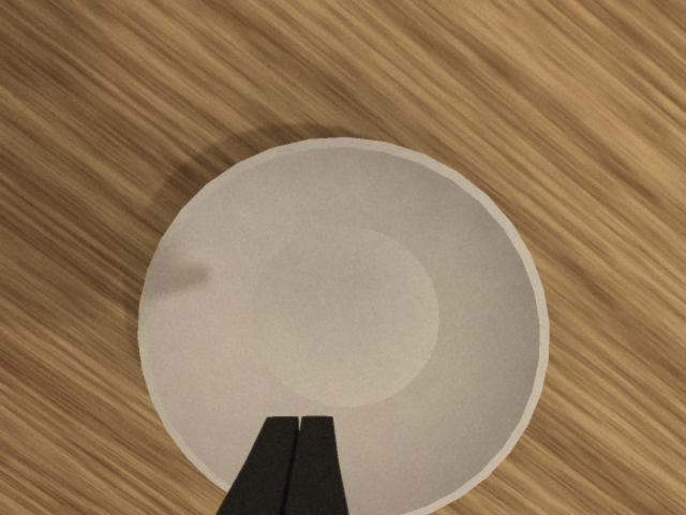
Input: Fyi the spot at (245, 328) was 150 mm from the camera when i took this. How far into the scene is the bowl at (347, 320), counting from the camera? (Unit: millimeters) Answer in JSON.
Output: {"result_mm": 149}
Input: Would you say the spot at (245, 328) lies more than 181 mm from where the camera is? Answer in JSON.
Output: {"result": false}
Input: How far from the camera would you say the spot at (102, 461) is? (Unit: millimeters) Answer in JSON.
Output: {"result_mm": 165}
